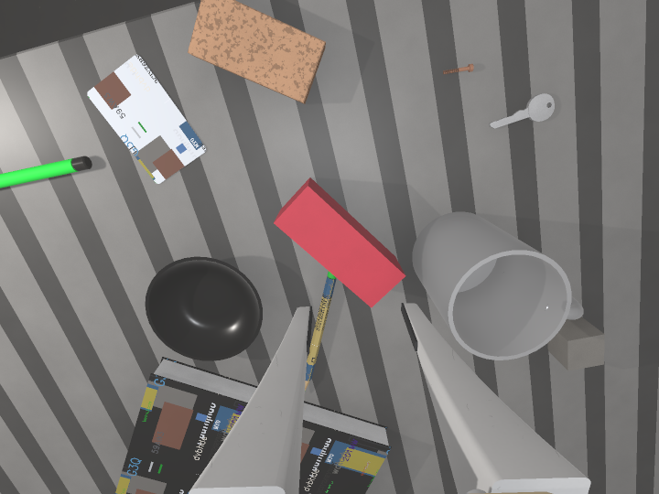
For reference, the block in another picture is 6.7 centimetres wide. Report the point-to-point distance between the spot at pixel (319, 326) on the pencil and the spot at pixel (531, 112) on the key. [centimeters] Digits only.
25.7

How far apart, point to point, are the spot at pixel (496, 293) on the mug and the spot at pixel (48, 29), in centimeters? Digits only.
138

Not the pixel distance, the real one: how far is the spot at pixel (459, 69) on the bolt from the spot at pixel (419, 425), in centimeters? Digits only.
35.1

